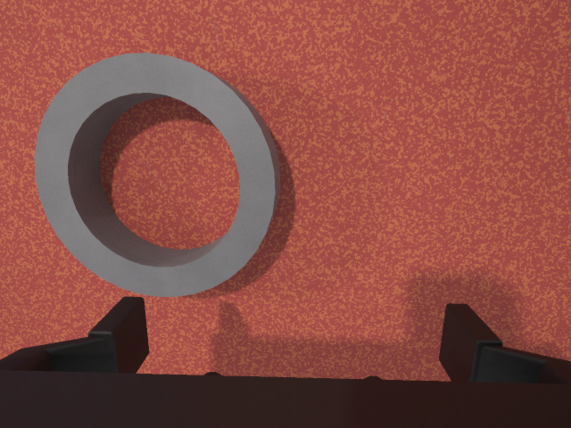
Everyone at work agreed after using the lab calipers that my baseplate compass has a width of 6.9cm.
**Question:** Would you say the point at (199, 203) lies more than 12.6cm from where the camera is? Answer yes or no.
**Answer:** Yes.

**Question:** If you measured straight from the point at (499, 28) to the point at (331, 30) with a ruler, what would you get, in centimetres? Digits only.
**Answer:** 7.1

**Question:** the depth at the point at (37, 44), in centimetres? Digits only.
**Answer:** 16.7

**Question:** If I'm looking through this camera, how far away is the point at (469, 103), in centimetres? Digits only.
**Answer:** 15.8

